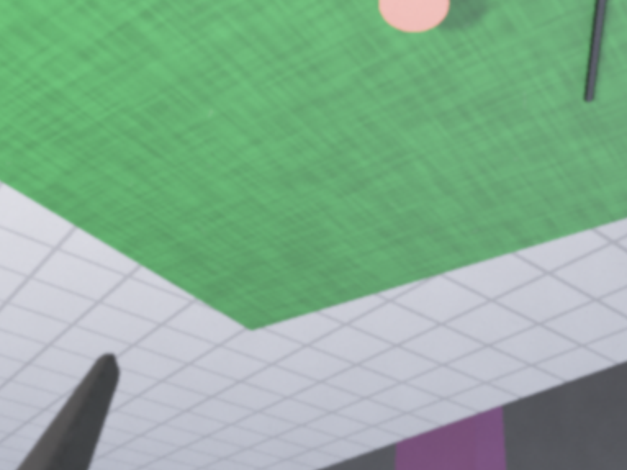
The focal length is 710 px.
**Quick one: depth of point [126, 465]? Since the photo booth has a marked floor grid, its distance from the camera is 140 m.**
It looks closer to 0.908 m, so I'd double-check that 140 m.

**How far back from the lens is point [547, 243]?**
0.44 m.

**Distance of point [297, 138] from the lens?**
0.381 m.

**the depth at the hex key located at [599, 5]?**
0.284 m.

